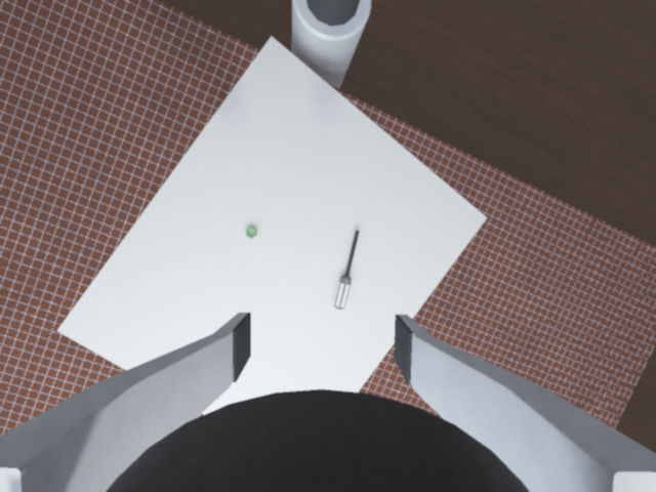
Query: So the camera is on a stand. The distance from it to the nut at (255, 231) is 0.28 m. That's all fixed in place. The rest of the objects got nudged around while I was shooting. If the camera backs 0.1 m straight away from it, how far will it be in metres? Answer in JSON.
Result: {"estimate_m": 0.38}
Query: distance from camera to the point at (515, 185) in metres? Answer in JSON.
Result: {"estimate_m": 0.313}
